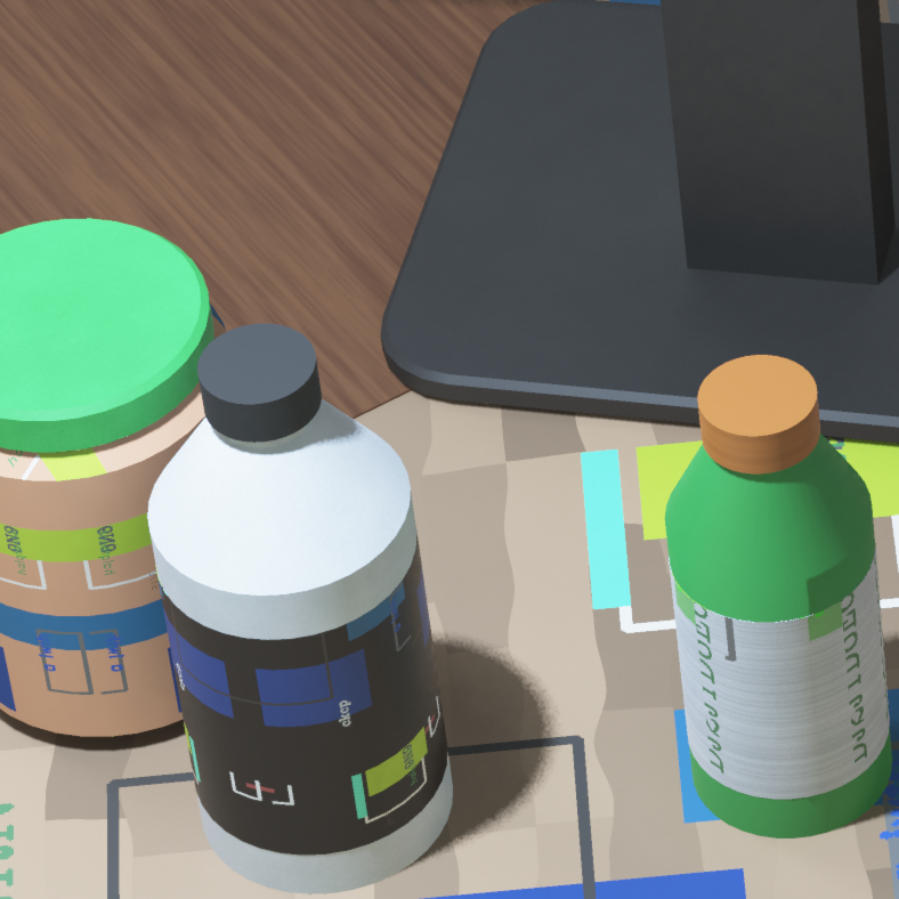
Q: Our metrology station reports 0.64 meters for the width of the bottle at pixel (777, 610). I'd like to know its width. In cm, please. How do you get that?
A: 0.64 meters can't be right, so I'll go by the picture.
Depth ≈ 173.2 cm
Opposite edges: (675, 605), (878, 587)
Apparent span = √((878 − 675)² + (605 − 587)²) = 204 px
Focal length ≈ 6770 px
Actual span = depth × apparent span ÷ focal length = 173.2 × 204 ÷ 6770 = 5.2 cm
